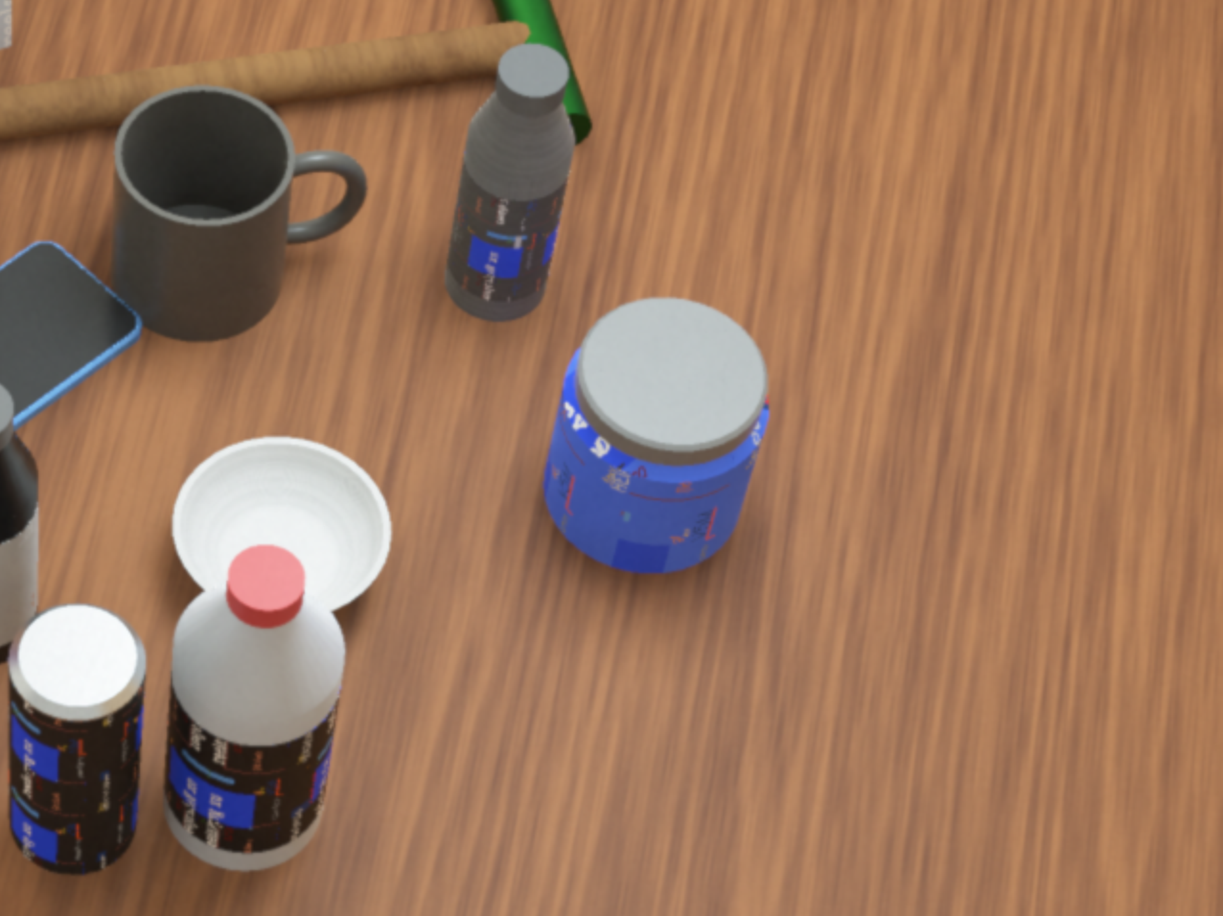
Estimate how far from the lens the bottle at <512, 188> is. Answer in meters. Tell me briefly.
1.57 m or so.
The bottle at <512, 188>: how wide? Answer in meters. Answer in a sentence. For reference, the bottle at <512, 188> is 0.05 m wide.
The answer is 0.05 m.
